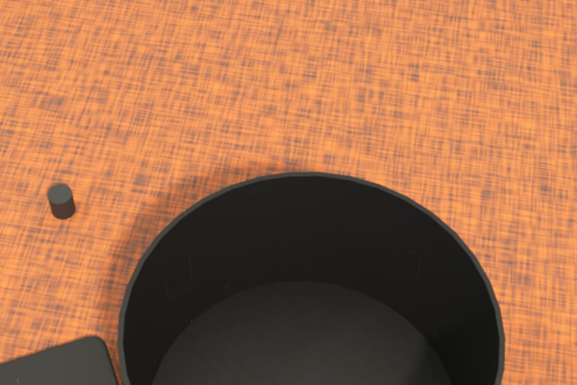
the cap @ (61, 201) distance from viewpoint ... 28.4 inches.
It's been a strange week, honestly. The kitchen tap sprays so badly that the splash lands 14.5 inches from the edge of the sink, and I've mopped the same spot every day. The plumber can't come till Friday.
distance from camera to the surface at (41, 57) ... 32.3 inches.
